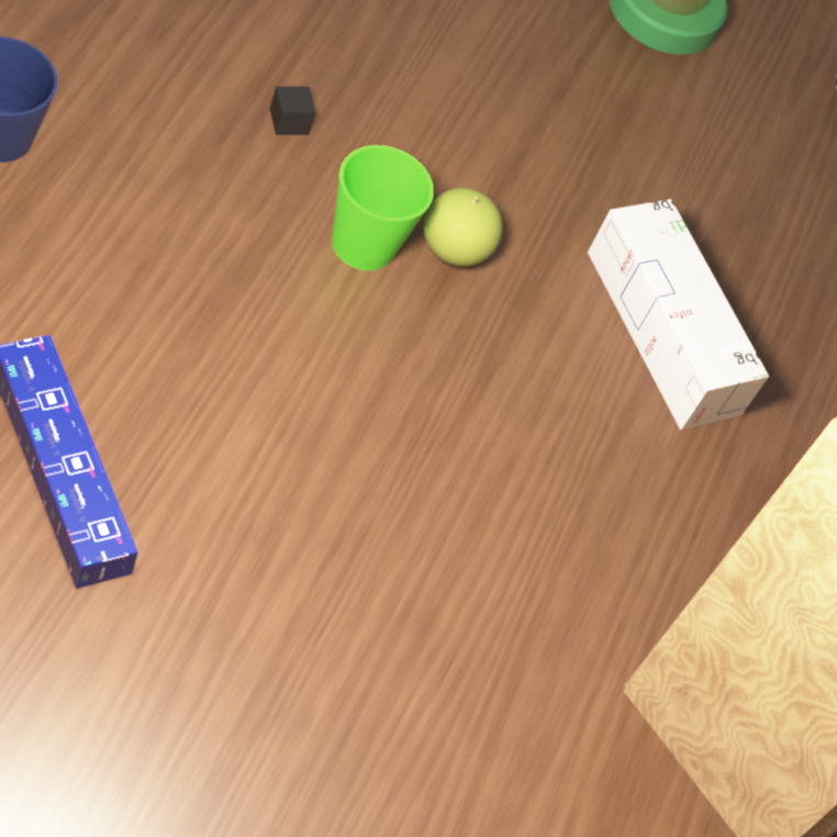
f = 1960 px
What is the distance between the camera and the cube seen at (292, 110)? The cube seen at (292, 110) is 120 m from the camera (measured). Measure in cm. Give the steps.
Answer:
120 m can't be right, so I'll go by the picture.
True size ≈ 4.2 cm
Edge pixels: (270, 110), (314, 110)
Size in the image = 314 − 270 = 44 px
Depth = focal length × true size ÷ size in the image = 1960 × 4.2 ÷ 44 = 187.1 cm
